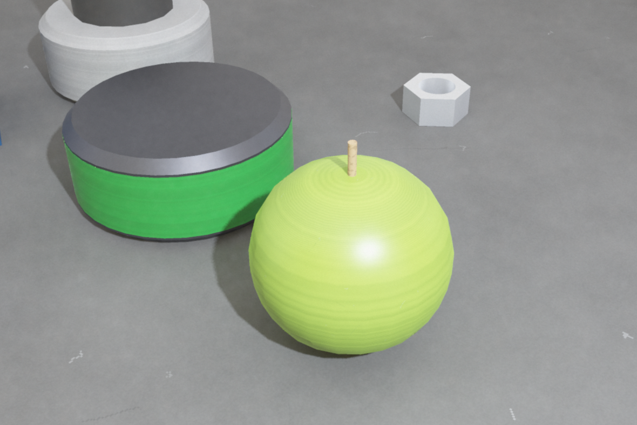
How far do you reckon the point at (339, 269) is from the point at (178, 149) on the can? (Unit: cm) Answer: 9.1 cm.
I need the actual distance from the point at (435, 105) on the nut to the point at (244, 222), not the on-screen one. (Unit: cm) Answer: 11.1 cm.
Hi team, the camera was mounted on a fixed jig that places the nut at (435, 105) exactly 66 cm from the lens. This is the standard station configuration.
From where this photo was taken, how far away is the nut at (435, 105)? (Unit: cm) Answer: 66 cm.
